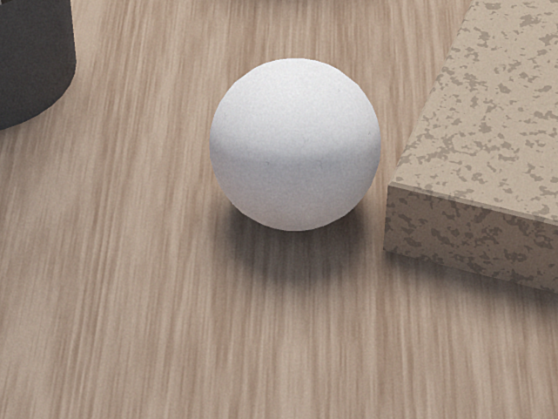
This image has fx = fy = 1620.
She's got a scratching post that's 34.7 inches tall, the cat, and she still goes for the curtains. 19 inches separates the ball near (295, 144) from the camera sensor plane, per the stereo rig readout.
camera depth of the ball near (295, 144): 19 inches
